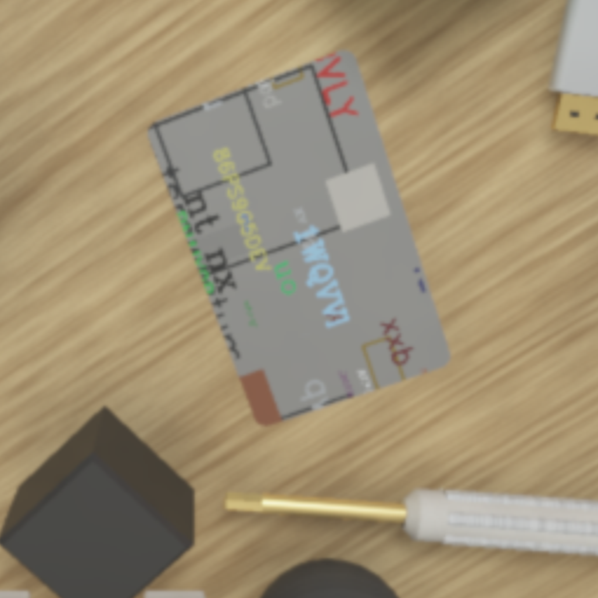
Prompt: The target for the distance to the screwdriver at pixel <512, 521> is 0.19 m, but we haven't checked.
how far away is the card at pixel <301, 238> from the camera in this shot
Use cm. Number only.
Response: 26.3

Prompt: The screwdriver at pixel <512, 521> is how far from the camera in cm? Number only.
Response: 27.4

